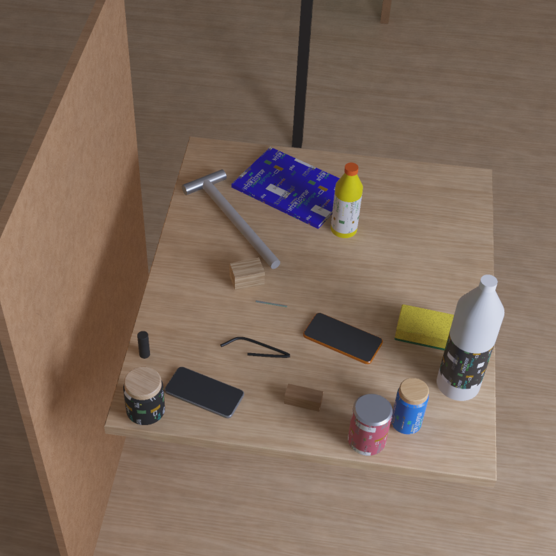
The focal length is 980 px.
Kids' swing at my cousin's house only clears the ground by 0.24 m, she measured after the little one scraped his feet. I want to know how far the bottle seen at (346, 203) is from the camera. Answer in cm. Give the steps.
Real size ≈ 6.1 cm
Endpoints: (333, 198), (361, 202)
Size in pixels = sqrt((361 - 333)^2 + (202 - 198)^2) = 28 px
Depth = focal length * real size / size in pixels = 980 * 6.1 / 28 = 213.5 cm
